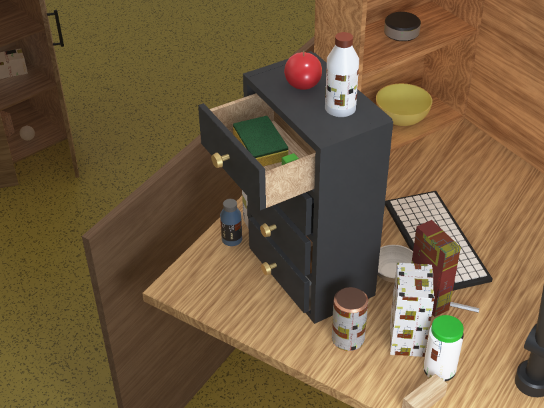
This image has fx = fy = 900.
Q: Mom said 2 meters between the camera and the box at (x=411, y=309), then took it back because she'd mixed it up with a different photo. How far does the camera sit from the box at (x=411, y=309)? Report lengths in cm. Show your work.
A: True size: about 7.6 cm
Endpoints: (391, 307), (431, 312)
Apparent size = sqrt((431 - 391)^2 + (312 - 307)^2) = 40 px
Distance from the camera = focal length * true size / apparent size = 900 * 7.6 / 40 = 171.0 cm
